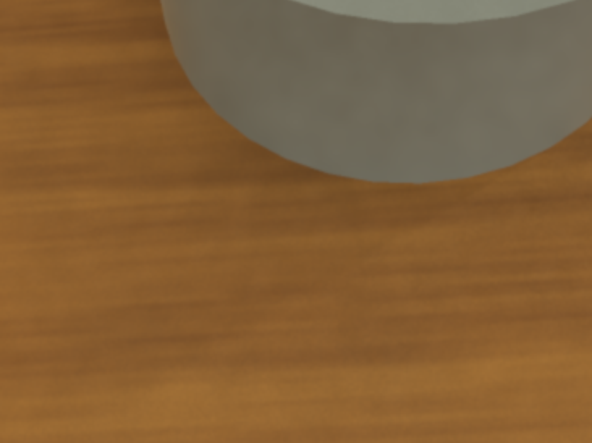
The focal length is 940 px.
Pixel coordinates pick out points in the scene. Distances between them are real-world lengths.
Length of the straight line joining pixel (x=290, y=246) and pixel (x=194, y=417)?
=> ~3.9 cm
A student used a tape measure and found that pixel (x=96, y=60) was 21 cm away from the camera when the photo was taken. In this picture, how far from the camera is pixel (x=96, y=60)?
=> 21 cm
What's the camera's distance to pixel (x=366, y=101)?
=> ~17.1 cm
